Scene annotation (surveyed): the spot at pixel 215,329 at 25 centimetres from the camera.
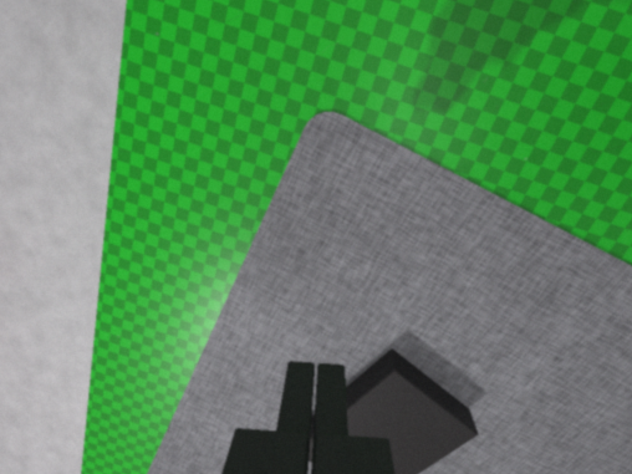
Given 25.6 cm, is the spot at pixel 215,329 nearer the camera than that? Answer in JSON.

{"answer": true}

